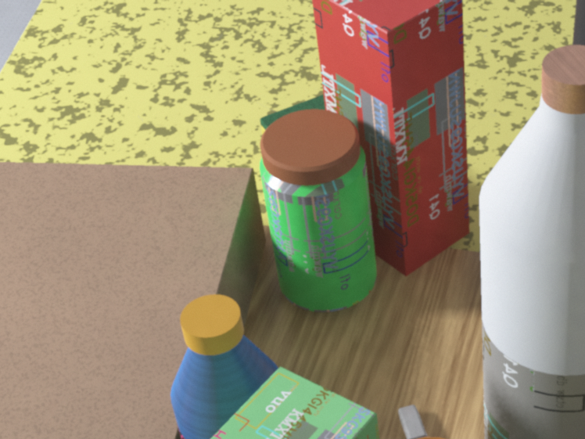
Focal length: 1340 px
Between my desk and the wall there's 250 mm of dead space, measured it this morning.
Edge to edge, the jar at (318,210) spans 66 mm.
